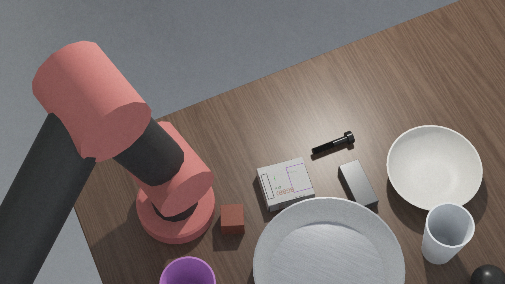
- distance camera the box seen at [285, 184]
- 1.41 m or so.
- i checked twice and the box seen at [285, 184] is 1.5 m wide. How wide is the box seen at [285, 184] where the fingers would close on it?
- About 0.08 m, going by the photo. Is 1.5 m a typo?
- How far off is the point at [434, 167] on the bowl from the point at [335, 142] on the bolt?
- 0.17 m or so.
